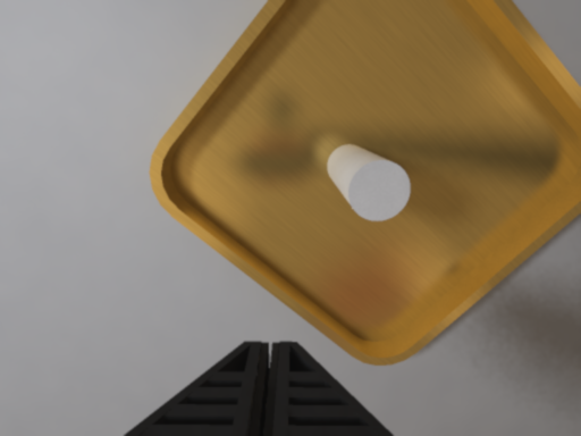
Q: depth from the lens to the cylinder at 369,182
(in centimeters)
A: Roughly 14.7 cm
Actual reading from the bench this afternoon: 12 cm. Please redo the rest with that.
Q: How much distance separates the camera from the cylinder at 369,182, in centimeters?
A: 12 cm
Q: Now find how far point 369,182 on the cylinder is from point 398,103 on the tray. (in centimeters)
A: Roughly 7.1 cm
